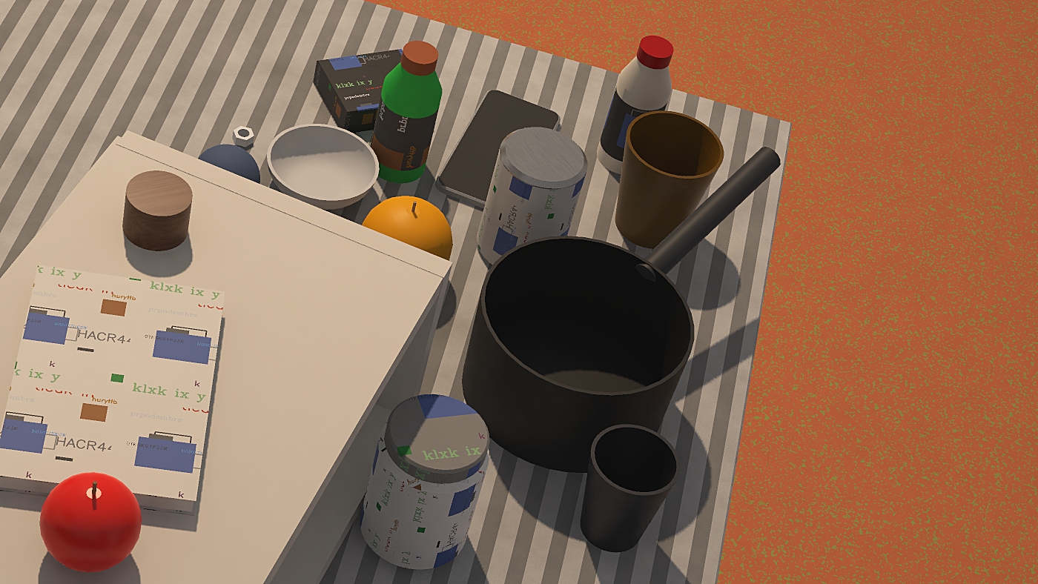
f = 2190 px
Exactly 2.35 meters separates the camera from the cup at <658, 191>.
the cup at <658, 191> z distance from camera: 2.35 meters.
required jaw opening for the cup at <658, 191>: 0.1 meters.
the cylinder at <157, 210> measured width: 0.06 meters.
